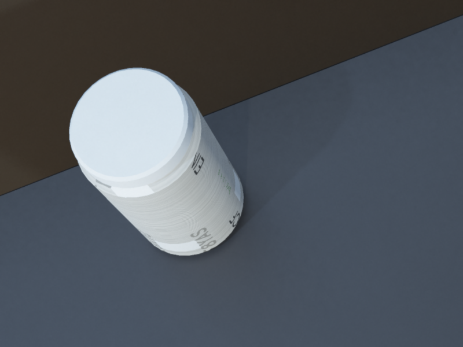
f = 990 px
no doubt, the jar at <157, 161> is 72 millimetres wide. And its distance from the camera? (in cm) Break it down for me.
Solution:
Physical size: about 7.2 cm (from the question)
Edge pixels: (114, 206), (203, 117)
Size in the image = sqrt((203 - 114)^2 + (206 - 117)^2) = 126 px
Distance from the camera = focal length * physical size / size in the image = 990 * 7.2 / 126 = 56.6 cm
